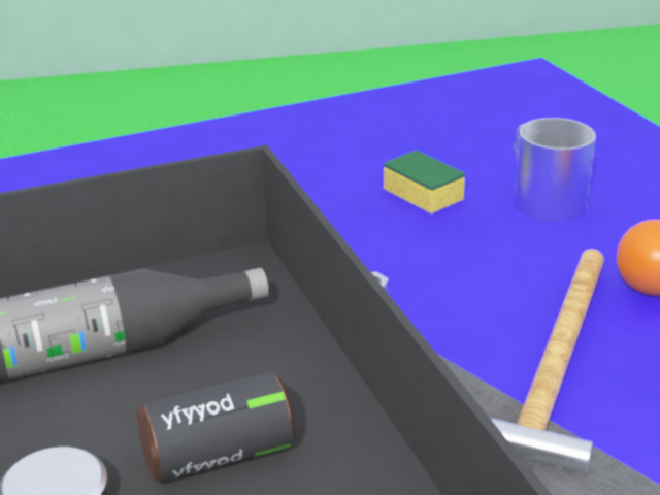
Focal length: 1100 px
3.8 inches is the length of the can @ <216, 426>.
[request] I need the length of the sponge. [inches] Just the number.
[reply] 3.1
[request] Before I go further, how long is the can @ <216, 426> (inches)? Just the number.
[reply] 3.8
